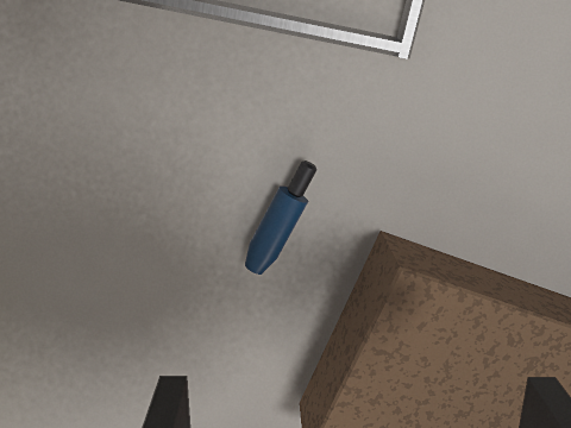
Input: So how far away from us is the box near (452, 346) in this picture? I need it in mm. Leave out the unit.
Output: 167
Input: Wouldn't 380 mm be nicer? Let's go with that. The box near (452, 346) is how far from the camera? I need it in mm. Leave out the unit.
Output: 167
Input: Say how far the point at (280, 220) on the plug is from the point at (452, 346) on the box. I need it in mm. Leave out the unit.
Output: 64
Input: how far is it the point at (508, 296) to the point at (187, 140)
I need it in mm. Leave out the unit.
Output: 109
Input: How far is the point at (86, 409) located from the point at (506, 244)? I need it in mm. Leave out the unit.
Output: 161
